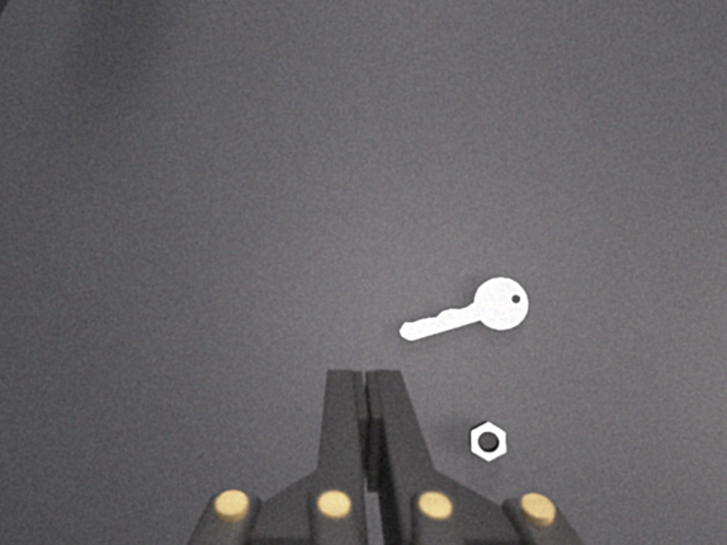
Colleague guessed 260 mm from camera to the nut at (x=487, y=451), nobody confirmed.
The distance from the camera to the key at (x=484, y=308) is 234 mm.
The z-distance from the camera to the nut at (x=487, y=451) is 228 mm.
